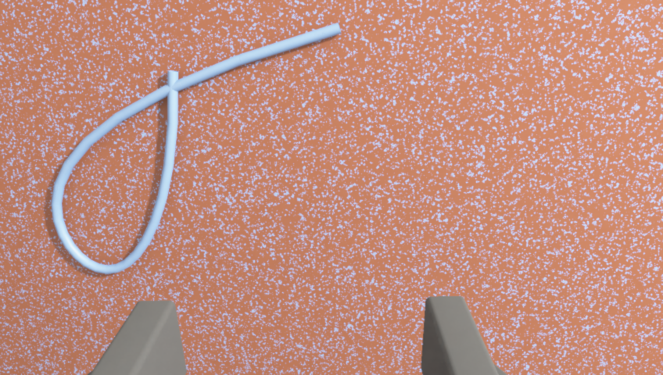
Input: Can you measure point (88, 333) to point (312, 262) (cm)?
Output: About 15 cm apart.
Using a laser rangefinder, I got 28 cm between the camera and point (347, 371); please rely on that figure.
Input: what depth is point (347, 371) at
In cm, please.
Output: The stated value is 28 cm.
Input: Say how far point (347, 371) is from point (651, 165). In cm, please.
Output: Straight line: 20 cm.
